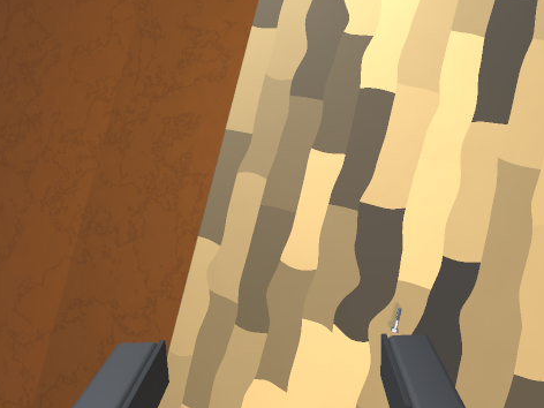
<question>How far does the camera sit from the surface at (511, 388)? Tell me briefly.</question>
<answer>About 34.3cm.</answer>
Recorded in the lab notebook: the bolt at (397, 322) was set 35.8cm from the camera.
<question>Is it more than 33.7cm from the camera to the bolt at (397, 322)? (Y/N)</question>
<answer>Y.</answer>
